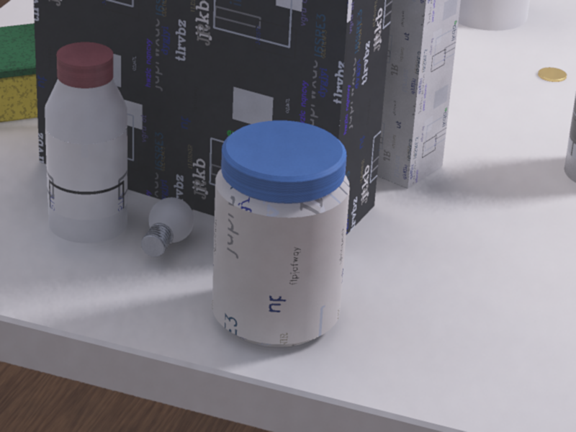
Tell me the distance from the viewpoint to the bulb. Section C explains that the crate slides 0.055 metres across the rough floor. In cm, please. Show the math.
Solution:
Actual size ~ 2.3 cm
Edges: (152, 208), (175, 241)
Apparent size = sqrt((175 - 152)**2 + (241 - 208)**2) = 40 px
Focal length ~ 1620 px
Depth = focal length * actual size / apparent size = 1620 * 2.3 / 40 = 93.1 cm
